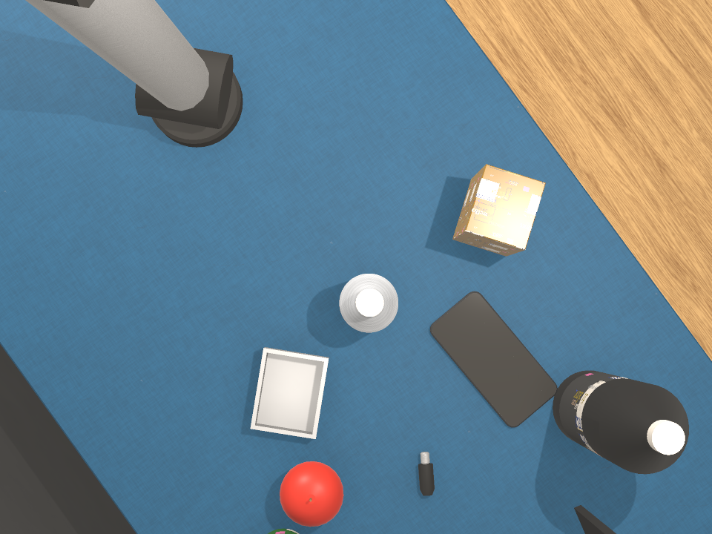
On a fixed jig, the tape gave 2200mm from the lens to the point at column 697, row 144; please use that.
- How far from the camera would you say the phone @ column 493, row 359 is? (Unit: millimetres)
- ~1269mm
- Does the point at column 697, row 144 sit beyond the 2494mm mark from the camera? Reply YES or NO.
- NO
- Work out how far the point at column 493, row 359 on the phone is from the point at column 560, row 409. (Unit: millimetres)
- ~97mm
